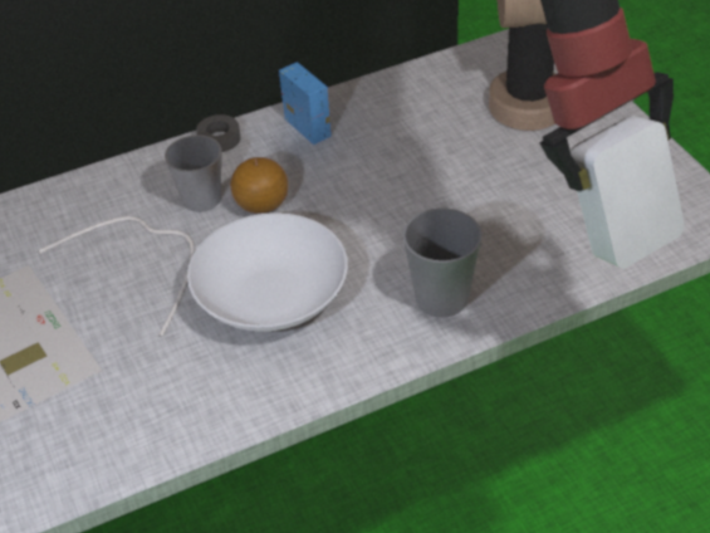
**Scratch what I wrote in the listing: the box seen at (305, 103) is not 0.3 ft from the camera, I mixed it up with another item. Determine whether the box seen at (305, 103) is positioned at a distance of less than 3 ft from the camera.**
No.

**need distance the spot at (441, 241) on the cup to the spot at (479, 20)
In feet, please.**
About 5.7 ft.

